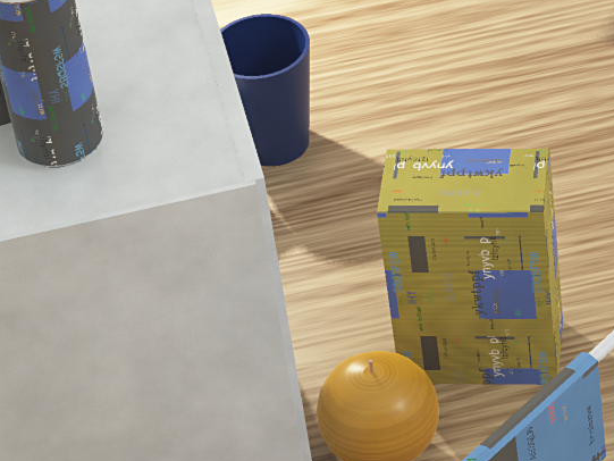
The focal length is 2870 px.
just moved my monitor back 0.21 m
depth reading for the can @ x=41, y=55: 1.67 m
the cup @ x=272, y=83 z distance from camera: 2.13 m
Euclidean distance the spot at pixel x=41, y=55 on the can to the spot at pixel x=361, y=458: 0.4 m
